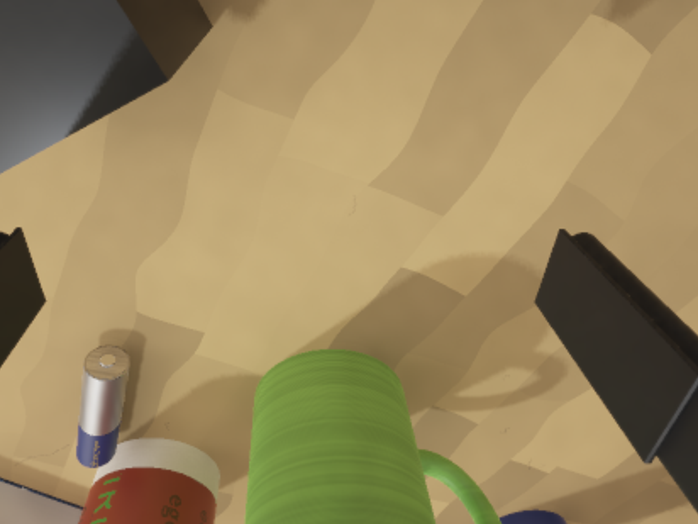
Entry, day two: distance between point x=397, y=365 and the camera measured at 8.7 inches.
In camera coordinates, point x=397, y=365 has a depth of 8.7 inches.
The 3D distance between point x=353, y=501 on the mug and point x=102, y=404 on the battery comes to 4.3 inches.
